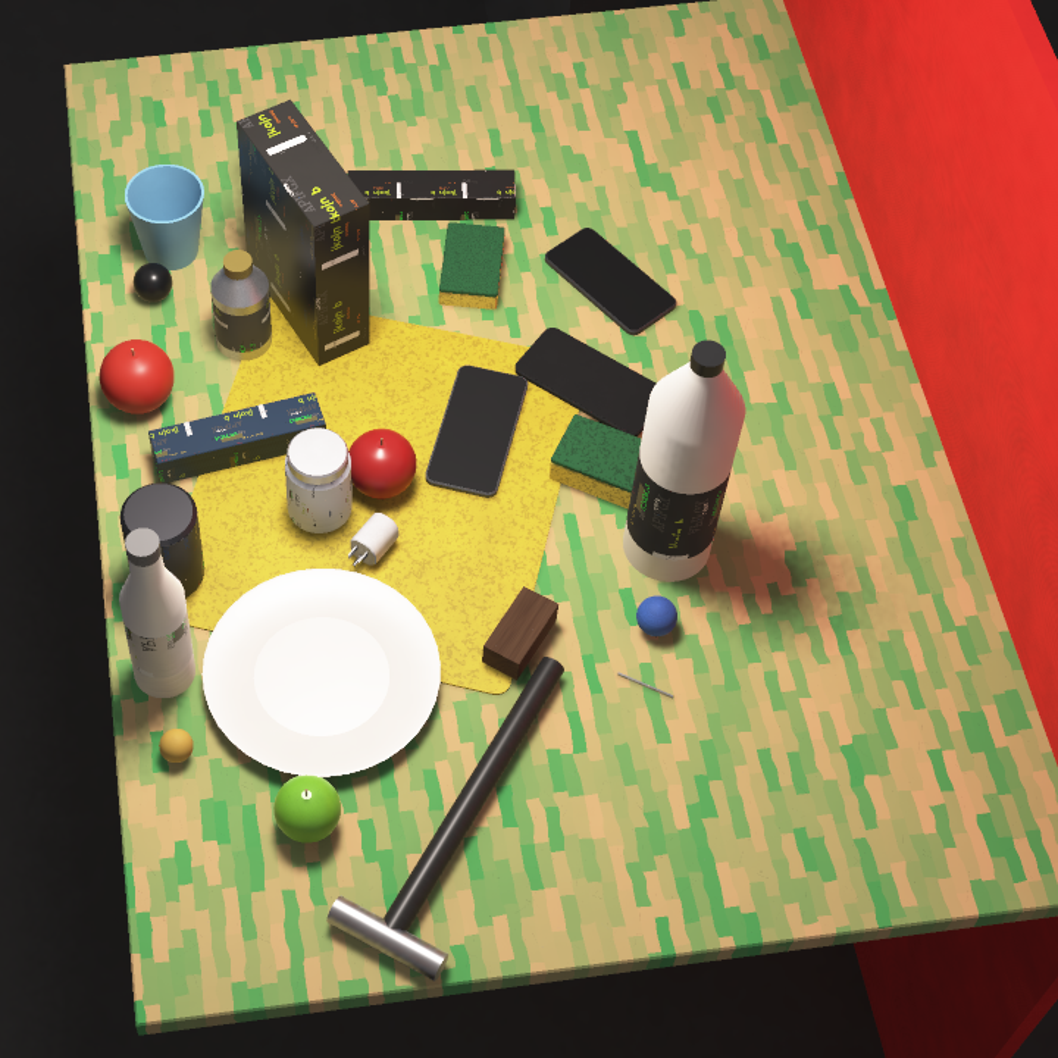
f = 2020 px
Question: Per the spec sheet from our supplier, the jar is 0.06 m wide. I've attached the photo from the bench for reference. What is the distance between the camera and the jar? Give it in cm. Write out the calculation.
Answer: Real size = 6.0 cm, as given
Edge pixels: (285, 481), (350, 479)
Size in the image = √((350 − 285)² + (481 − 479)²) = 65 px
Distance from the camera = focal length × real size / size in the image = 2020 × 6.0 / 65 = 186.5 cm
